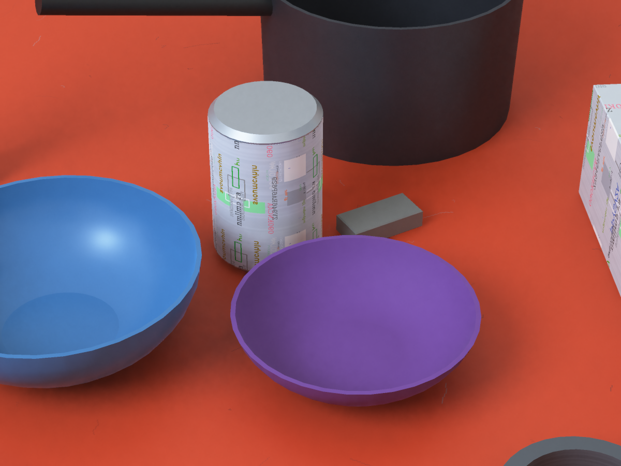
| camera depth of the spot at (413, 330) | 90 cm. |
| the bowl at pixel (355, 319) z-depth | 91.1 cm. |
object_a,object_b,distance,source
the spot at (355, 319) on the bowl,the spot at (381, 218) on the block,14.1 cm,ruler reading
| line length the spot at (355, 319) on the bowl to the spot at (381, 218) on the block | 14.1 cm. |
